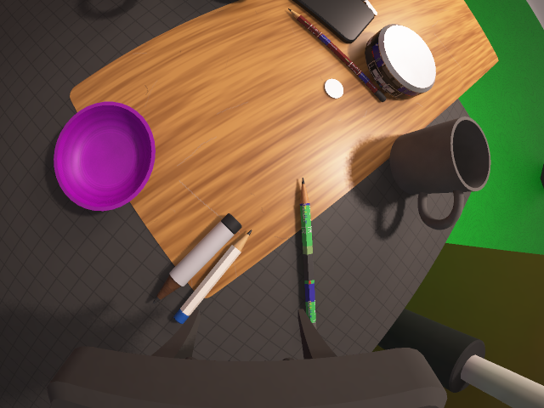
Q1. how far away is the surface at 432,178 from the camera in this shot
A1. Around 240 millimetres.

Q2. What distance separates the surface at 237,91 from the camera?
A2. Around 244 millimetres.

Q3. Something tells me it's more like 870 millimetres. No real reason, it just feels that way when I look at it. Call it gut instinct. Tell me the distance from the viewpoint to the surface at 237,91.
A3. Around 244 millimetres.

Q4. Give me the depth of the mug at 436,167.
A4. Around 228 millimetres.

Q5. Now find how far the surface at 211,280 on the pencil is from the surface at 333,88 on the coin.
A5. Around 212 millimetres.

